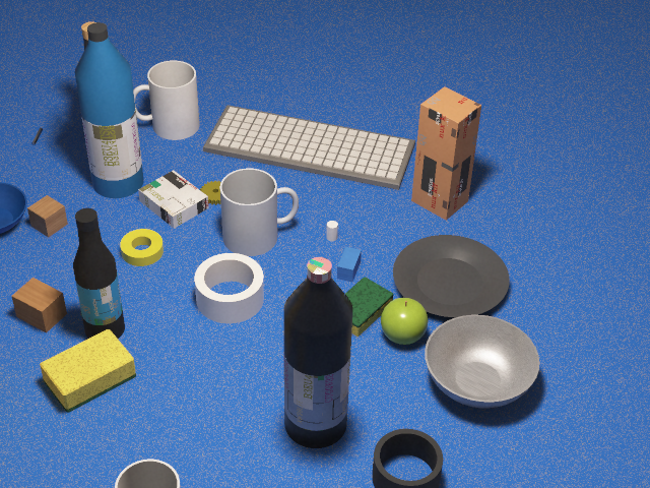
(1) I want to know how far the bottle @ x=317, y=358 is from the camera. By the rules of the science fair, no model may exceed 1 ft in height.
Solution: 4.8 ft
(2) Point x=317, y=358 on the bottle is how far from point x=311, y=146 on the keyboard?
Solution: 2.2 ft
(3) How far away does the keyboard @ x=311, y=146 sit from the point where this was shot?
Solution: 6.7 ft
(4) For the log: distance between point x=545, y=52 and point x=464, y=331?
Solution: 2.7 ft
